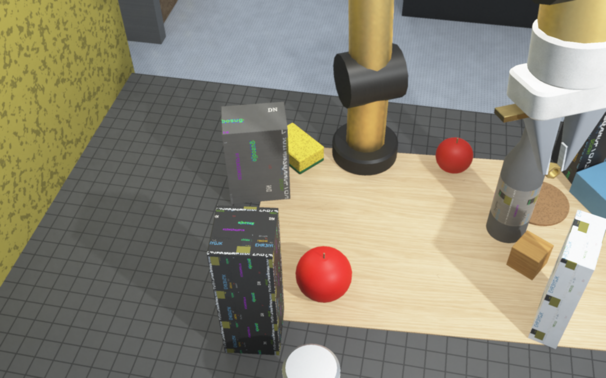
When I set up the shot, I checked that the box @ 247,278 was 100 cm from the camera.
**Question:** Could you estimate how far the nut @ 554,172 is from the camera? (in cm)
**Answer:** ~79 cm

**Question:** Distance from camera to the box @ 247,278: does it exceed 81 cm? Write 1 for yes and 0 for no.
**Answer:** 1

